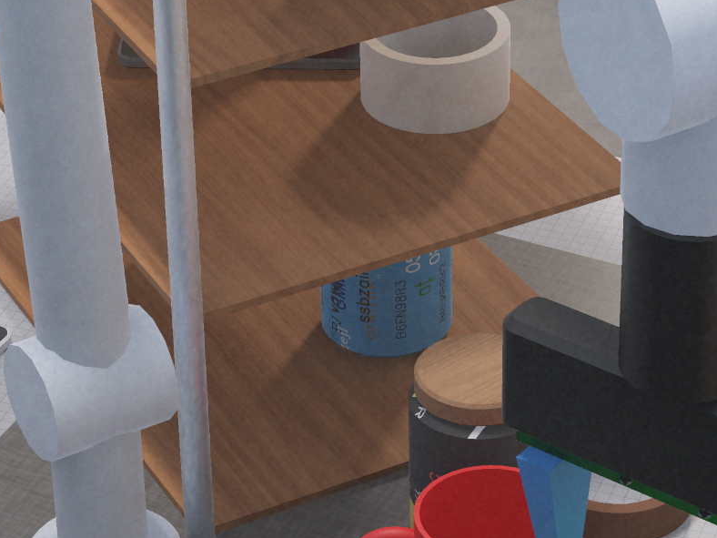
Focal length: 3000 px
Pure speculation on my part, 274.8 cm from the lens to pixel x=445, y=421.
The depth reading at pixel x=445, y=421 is 166.1 cm.
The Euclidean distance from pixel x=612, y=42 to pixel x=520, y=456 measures 20.6 cm.
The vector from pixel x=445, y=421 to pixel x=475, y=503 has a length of 4.8 cm.
